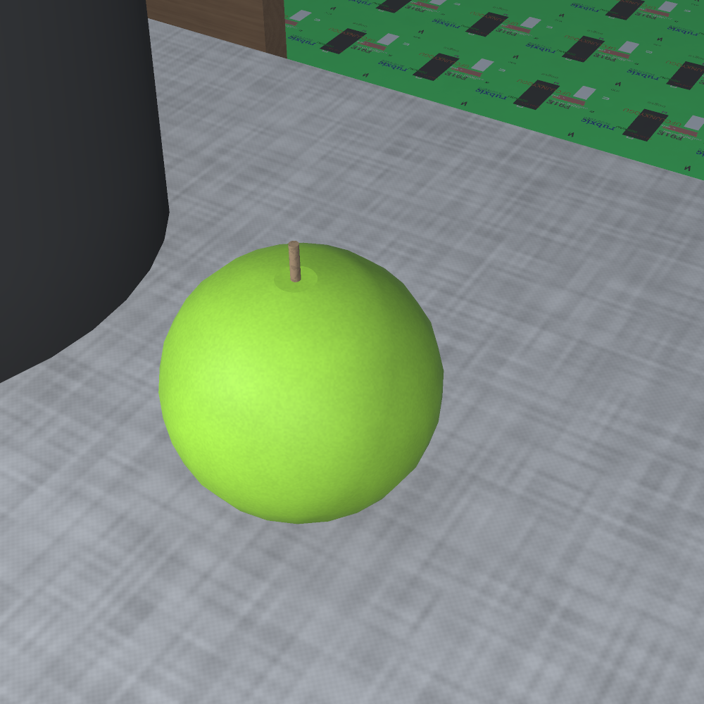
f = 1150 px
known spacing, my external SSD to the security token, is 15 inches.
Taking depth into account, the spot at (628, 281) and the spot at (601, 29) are 86.4 inches apart.
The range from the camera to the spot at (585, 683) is 10.4 inches.
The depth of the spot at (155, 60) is 19.5 inches.
